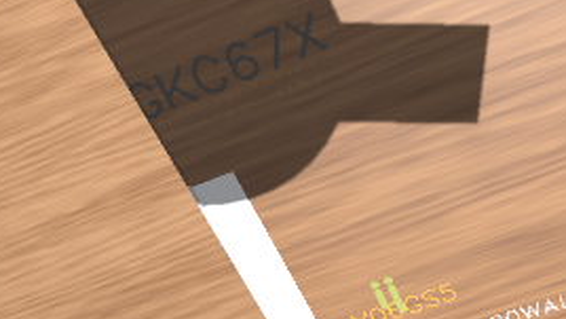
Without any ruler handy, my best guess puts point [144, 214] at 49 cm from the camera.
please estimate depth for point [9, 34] ~100.5 cm
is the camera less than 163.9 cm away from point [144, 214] yes
